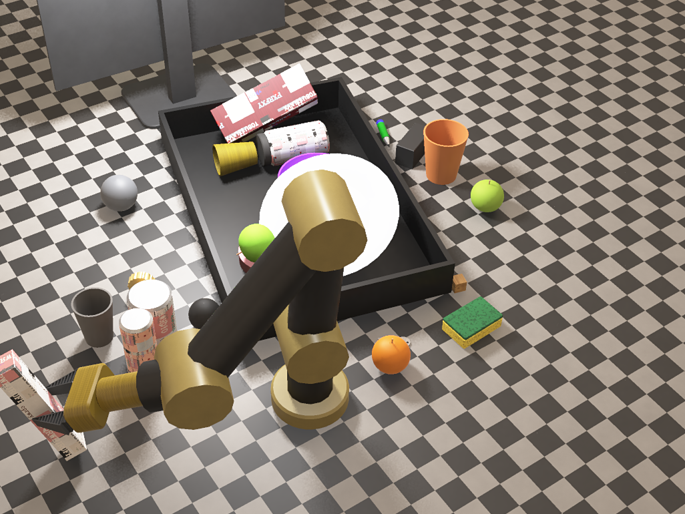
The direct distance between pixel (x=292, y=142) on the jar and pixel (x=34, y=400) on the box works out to 0.8 m.
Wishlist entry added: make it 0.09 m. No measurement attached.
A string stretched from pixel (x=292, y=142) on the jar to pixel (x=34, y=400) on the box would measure 0.8 m.
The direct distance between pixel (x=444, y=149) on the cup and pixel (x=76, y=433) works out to 0.88 m.
